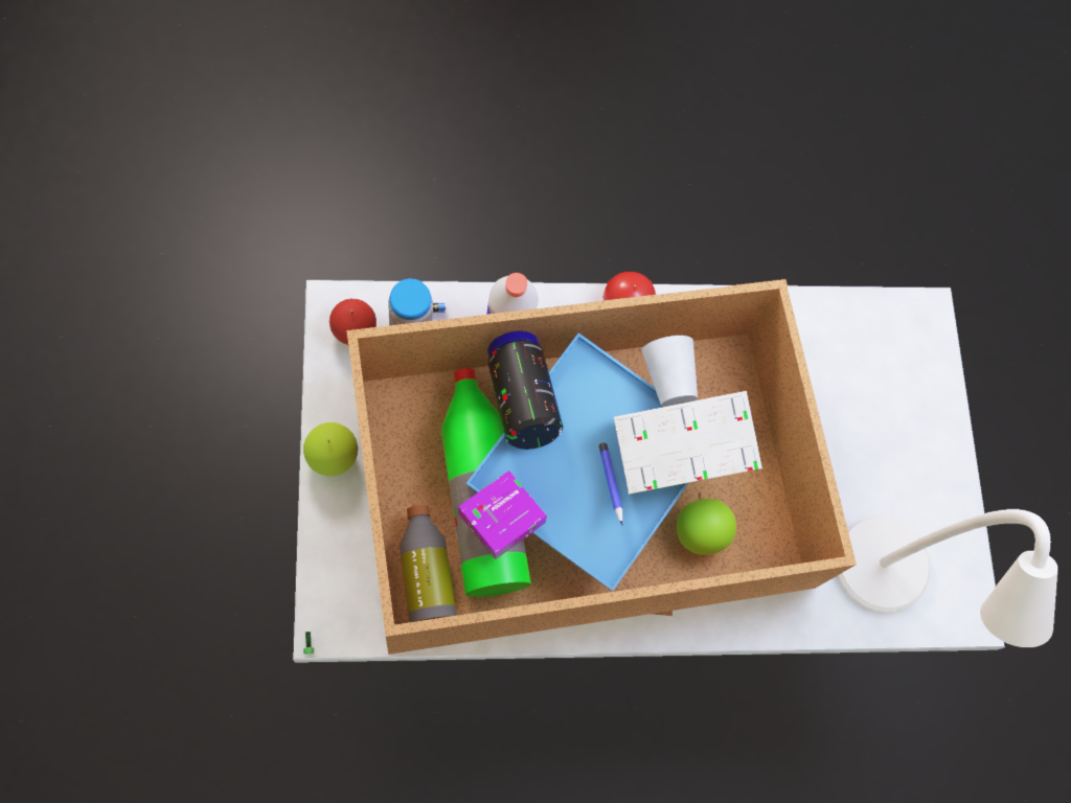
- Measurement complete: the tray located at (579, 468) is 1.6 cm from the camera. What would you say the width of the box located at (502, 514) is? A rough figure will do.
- Maybe 0.1 metres.
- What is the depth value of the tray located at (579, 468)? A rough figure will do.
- I think there's been a mix-up: it looks like 1.6 metres, not 1.6 cm.
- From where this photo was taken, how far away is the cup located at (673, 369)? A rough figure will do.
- 1.6 metres.
